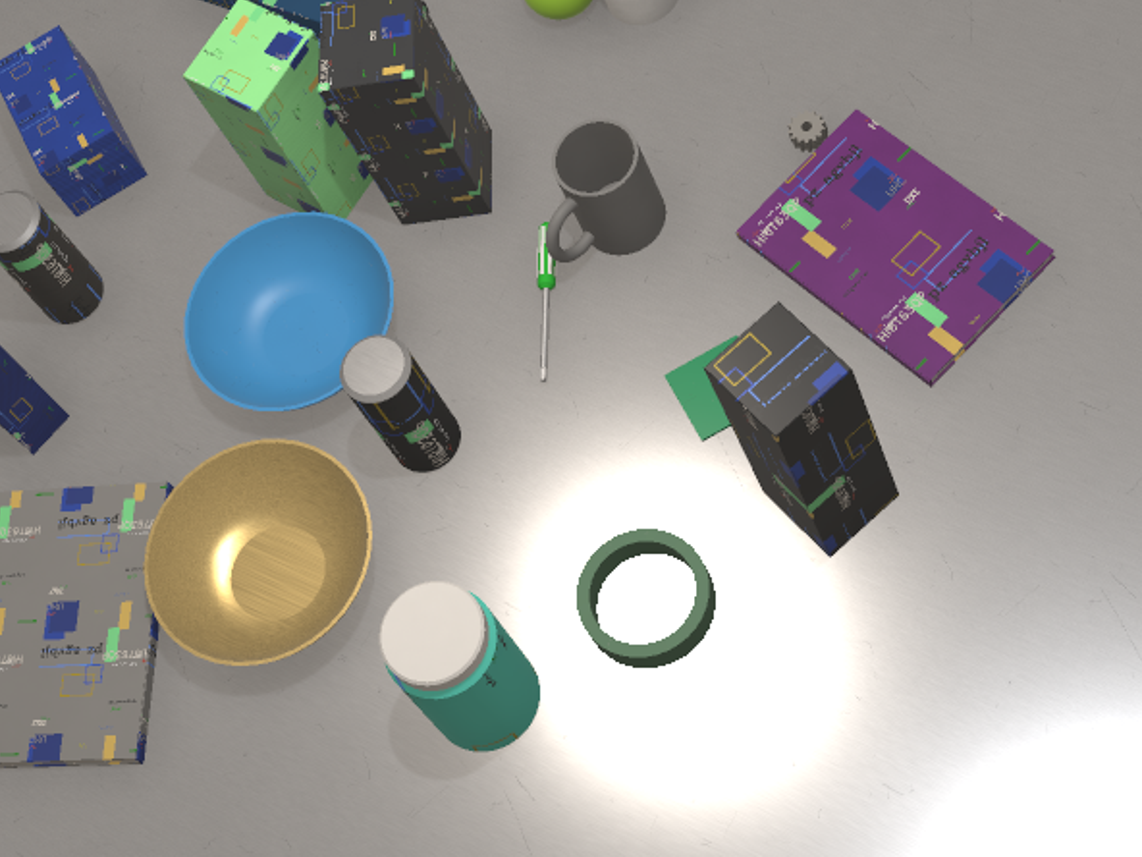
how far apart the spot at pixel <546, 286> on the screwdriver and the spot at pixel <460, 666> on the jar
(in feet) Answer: 1.2 ft
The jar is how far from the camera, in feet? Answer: 5.9 ft
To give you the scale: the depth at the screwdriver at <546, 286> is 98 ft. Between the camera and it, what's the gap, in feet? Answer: That 98 ft doesn't fit this picture. I'd estimate 6.8 ft.
